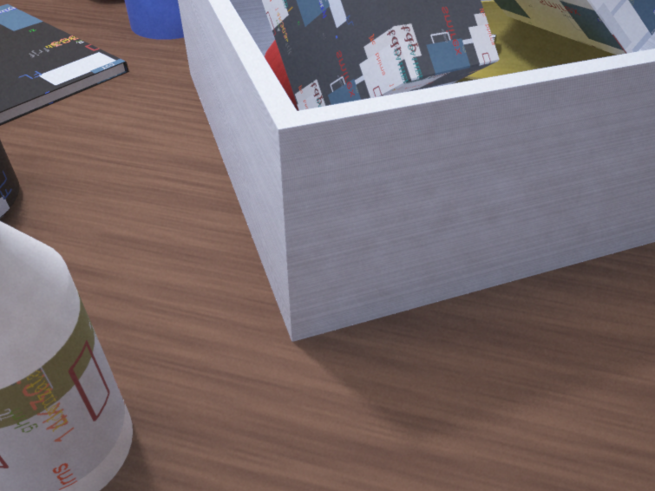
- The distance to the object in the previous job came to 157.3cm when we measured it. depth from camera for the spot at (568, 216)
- 29.4cm.
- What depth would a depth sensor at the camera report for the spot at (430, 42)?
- 27.5cm.
